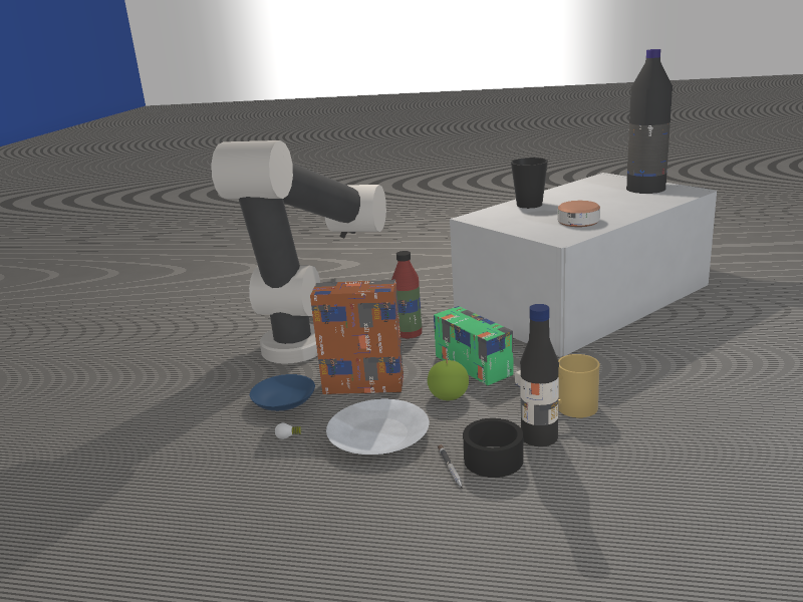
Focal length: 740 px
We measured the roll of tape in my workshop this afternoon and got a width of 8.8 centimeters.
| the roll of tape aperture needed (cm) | 8.8 |
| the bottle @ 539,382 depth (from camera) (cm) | 114.3 |
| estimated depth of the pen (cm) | 114.3 |
